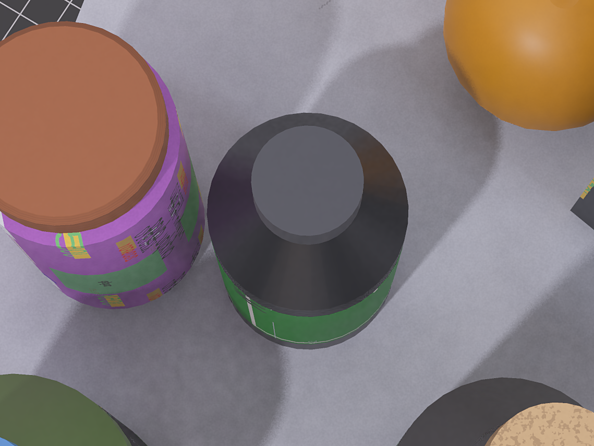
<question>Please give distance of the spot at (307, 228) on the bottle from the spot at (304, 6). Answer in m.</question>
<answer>Roughly 0.168 metres</answer>
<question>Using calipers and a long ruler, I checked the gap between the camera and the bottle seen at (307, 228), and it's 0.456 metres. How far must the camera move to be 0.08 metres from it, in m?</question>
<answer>0.376 metres</answer>
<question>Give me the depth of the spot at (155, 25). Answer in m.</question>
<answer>Roughly 0.602 metres</answer>
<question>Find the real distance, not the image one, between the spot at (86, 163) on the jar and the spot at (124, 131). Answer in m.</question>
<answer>Roughly 0.013 metres</answer>
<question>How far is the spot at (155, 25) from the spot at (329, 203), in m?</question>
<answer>Roughly 0.167 metres</answer>
